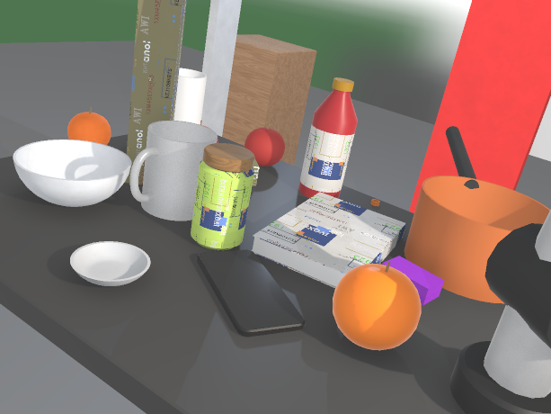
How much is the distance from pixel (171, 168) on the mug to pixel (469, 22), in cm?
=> 165.2
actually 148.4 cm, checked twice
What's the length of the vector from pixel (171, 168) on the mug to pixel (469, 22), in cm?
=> 148.4
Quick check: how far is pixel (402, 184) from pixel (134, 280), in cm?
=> 281.6
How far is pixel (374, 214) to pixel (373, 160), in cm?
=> 284.4
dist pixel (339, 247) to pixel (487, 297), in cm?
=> 16.5
